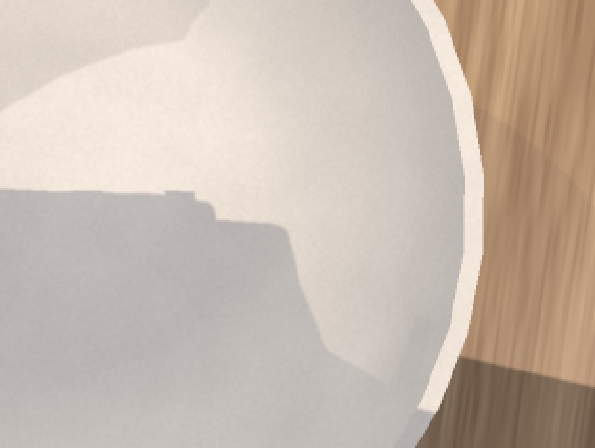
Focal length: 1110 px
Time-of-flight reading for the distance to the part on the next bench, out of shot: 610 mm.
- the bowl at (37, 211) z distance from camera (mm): 202
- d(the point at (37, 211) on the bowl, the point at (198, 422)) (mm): 49
